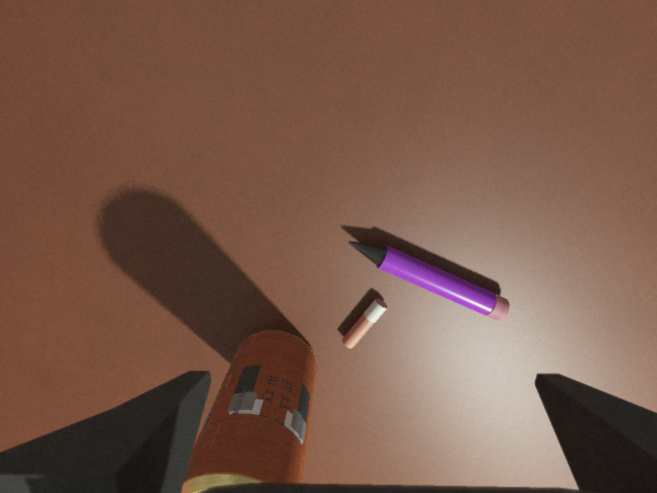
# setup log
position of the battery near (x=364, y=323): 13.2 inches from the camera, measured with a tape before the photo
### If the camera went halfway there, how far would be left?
Going by the figure you gave, it's 6.6 inches.

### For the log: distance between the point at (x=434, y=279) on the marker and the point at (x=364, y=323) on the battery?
It comes to 3 inches.

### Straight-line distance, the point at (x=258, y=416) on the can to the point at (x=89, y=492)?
7.4 inches

